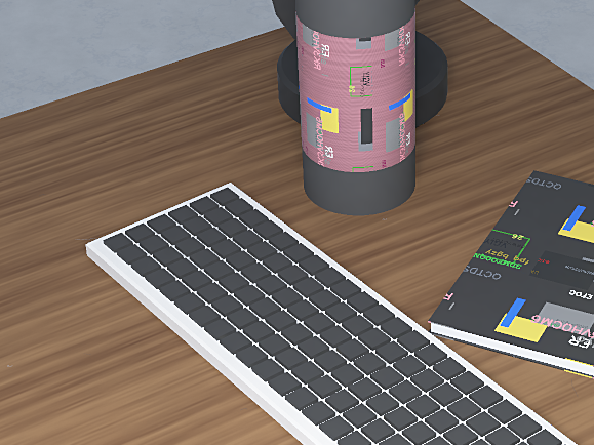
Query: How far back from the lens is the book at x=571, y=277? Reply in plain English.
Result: In camera coordinates, the book at x=571, y=277 has a depth of 4.3 ft.
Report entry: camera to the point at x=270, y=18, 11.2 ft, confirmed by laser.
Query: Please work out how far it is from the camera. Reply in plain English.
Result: The point at x=270, y=18 has a depth from the camera of 11.2 ft.
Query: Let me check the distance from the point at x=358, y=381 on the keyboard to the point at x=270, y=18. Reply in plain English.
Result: Taking depth into account, the point at x=358, y=381 on the keyboard and the point at x=270, y=18 are 7.4 ft apart.
